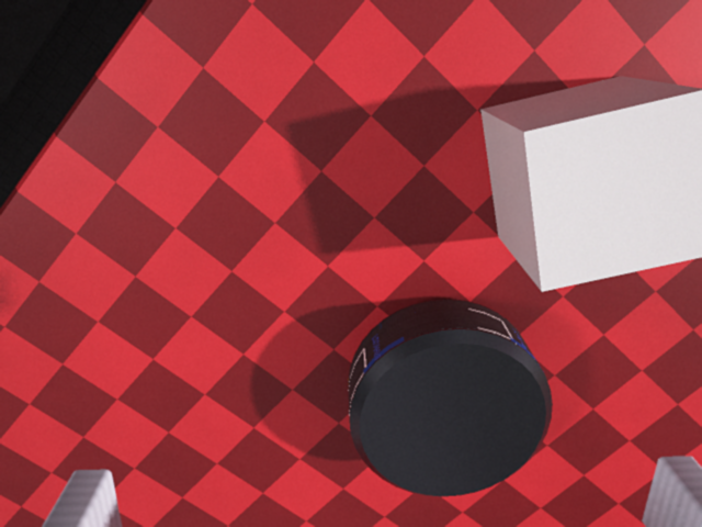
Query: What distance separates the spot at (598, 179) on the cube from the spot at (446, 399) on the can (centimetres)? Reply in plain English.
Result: Around 10.3 centimeters, point to point.
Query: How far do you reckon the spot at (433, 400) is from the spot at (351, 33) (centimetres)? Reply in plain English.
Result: 14.5 centimeters or so.
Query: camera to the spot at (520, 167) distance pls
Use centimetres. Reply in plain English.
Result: 18 centimeters.
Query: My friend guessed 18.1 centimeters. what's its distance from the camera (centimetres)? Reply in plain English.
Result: 18 centimeters.
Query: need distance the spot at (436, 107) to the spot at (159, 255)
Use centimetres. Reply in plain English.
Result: It's about 12.9 centimeters.
